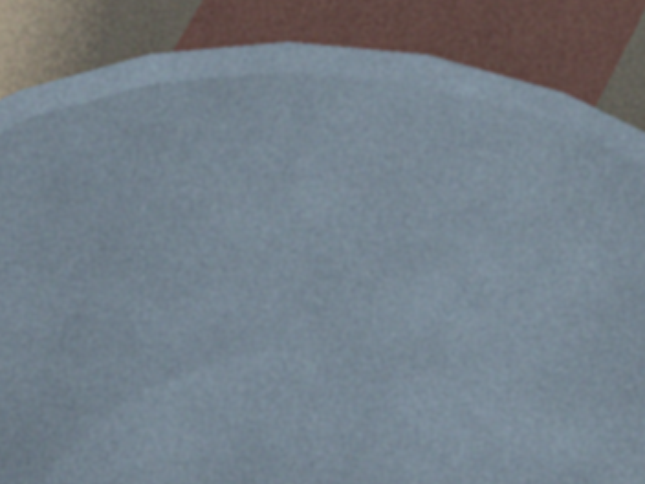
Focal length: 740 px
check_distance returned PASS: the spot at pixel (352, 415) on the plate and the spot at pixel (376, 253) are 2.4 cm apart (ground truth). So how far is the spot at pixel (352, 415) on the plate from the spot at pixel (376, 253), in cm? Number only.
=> 2.4
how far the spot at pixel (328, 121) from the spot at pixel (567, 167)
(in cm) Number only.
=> 2.6
